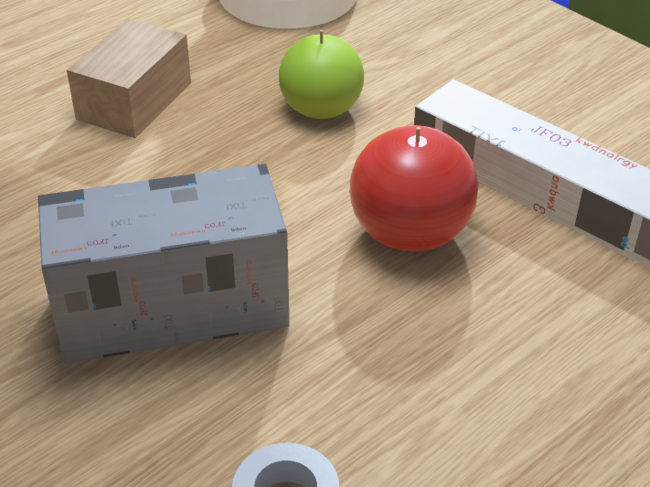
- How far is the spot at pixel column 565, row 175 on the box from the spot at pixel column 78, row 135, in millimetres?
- ~353 mm
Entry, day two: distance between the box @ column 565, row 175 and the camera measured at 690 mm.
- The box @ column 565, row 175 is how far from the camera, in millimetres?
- That's given as 690 mm.
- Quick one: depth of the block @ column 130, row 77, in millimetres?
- 760 mm from the camera.
